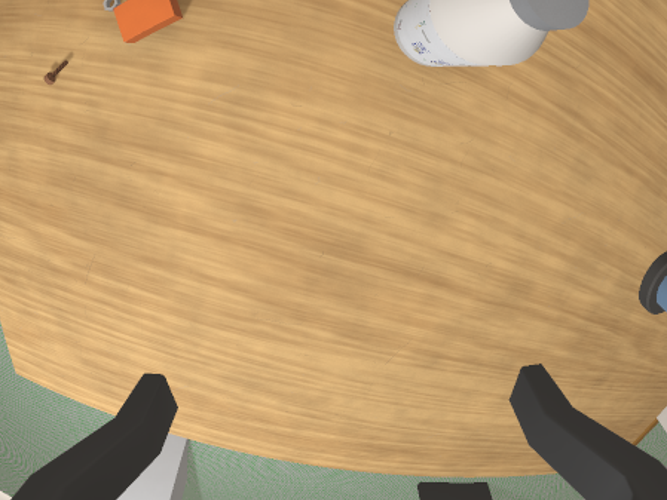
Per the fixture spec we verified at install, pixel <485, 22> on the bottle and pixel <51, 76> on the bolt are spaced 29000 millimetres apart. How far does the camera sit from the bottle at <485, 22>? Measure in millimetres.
130 millimetres.
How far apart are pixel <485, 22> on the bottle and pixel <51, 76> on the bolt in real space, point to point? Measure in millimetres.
I think there's been a mix-up: it looks like 342 millimetres, not 29000 millimetres.
